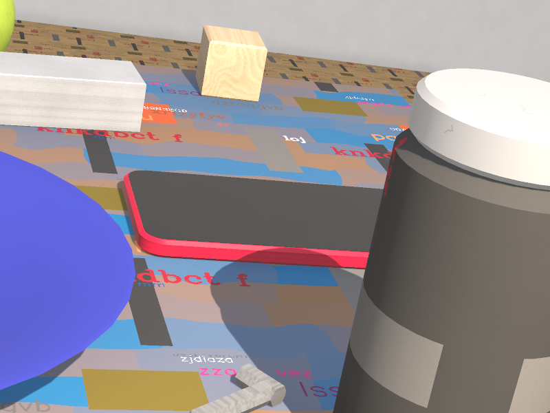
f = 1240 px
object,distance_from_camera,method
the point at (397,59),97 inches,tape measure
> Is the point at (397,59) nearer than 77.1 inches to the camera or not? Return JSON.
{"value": false}
